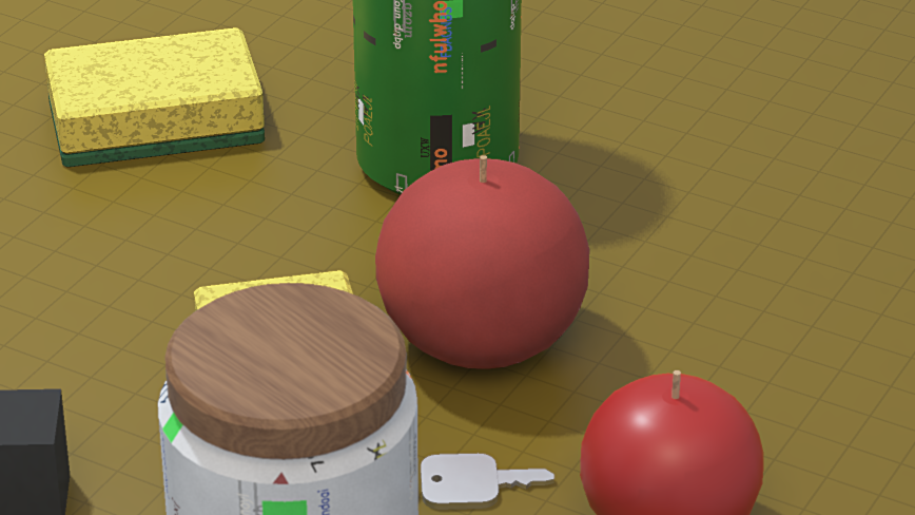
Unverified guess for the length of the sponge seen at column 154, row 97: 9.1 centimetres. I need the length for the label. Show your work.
Depth: about 114.3 cm
Edge pixels: (51, 109), (260, 83)
Size in the image = sqrt((260 - 51)^2 + (109 - 83)^2) = 211 px
Focal length: about 2770 px
Actual size = depth * size in the image / focal length = 114.3 * 211 / 2770 = 8.7 cm
